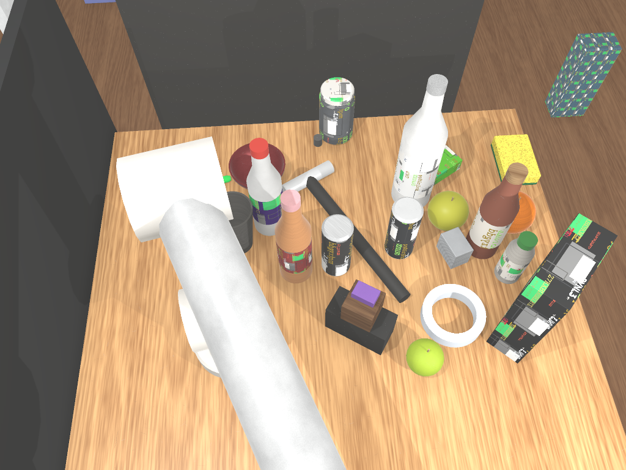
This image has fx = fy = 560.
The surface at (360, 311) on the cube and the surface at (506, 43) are 229 centimetres apart.
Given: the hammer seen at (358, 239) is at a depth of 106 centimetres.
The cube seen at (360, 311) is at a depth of 88 centimetres.
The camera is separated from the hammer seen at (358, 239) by 106 centimetres.
